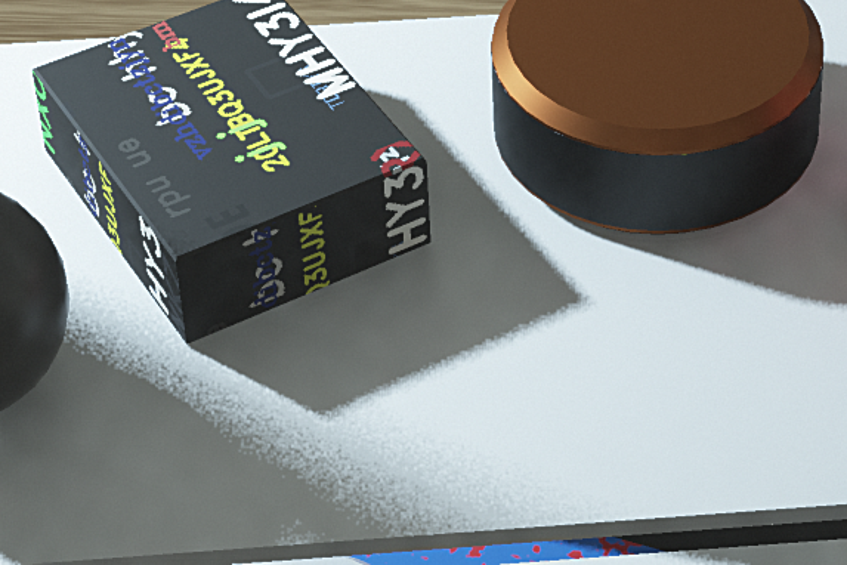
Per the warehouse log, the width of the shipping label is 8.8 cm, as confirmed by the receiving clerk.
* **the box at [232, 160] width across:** 7.5 cm
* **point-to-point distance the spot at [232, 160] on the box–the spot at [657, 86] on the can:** 10.6 cm
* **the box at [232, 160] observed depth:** 69.5 cm
